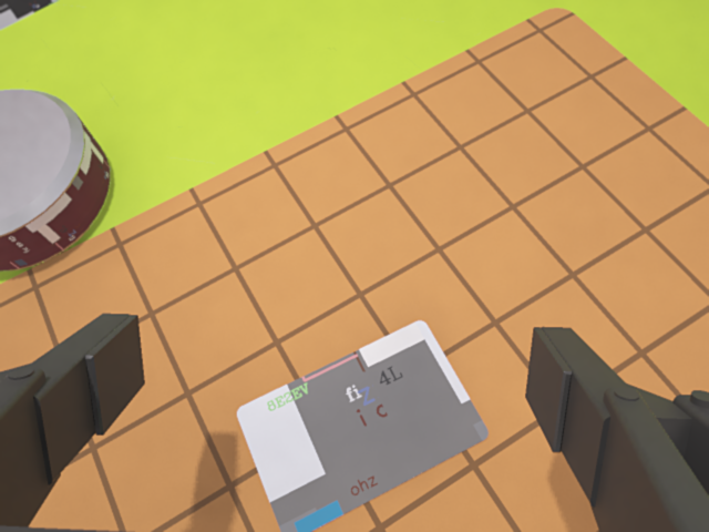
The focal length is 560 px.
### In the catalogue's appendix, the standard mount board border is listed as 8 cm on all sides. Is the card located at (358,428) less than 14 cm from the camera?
no

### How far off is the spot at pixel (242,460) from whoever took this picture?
22 cm

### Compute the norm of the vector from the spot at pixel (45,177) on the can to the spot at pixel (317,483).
17 cm

